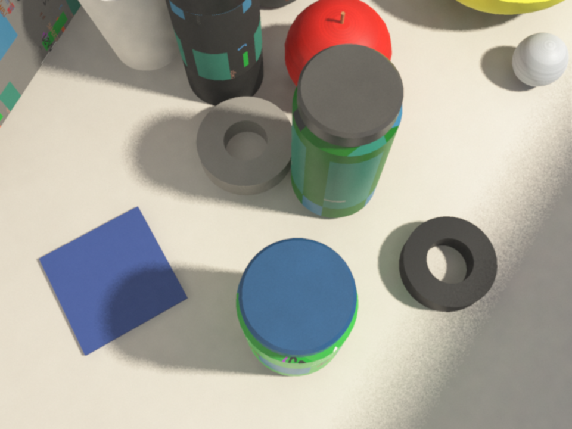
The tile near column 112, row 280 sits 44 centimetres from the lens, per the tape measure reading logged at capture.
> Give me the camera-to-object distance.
44 centimetres.
